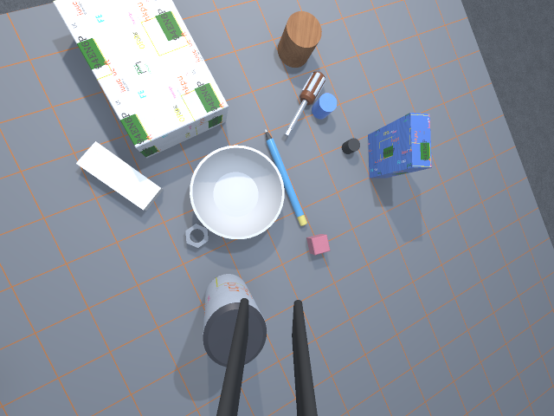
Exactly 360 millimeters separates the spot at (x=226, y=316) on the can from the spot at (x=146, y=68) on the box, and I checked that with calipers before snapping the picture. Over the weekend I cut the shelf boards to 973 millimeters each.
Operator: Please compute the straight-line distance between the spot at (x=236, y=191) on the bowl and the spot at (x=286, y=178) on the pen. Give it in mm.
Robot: 92 millimeters
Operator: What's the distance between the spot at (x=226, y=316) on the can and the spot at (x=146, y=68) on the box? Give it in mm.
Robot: 360 millimeters
